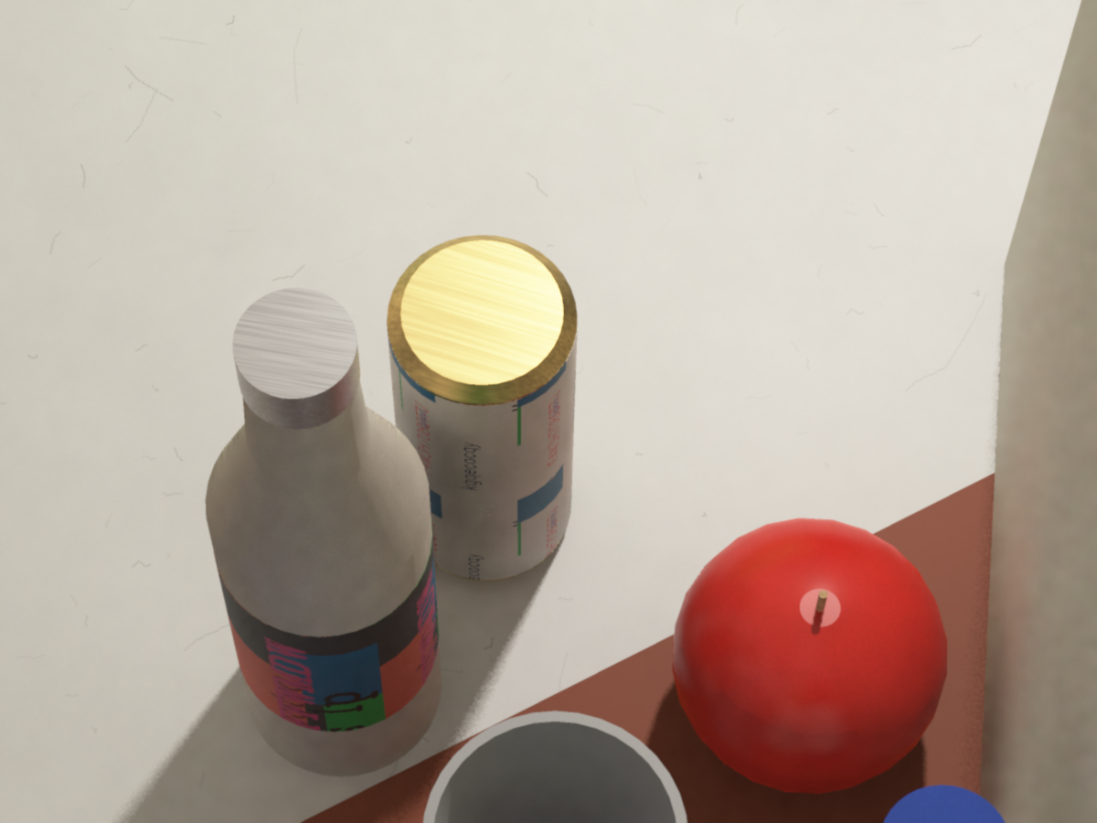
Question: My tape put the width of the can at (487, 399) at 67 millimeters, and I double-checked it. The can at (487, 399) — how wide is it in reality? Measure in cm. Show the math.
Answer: Actual span = 6.7 cm (given)
So the width is 6.7 cm.
